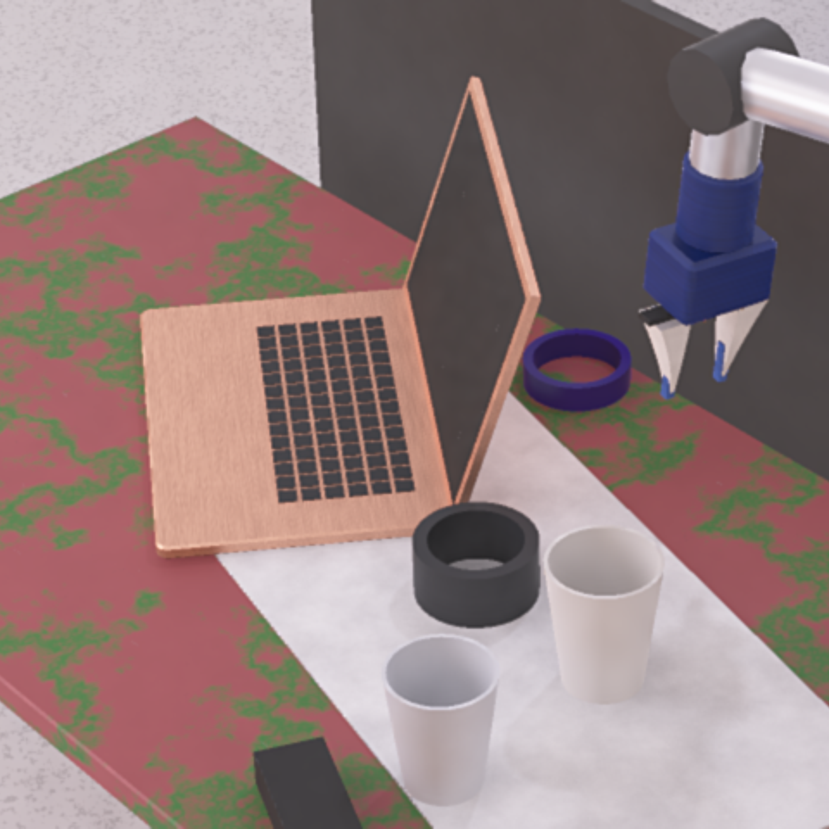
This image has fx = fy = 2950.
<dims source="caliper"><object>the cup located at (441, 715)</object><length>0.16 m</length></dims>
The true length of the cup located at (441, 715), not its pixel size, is 0.16 m.
